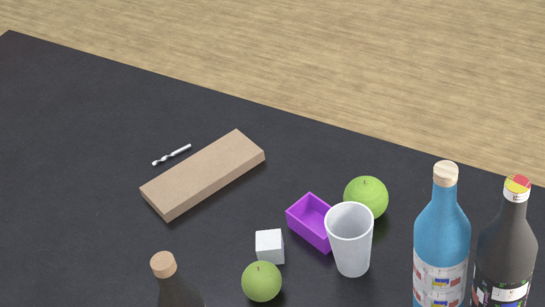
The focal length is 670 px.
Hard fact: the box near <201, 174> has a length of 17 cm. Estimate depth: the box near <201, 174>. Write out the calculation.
Actual span = 17.0 cm (from the question)
Edge pixels: (152, 206), (252, 141)
Span in pixels = sqrt((252 - 152)**2 + (206 - 141)**2) = 119 px
Distance = focal length * actual span / span in pixels = 670 * 17.0 / 119 = 95.7 cm
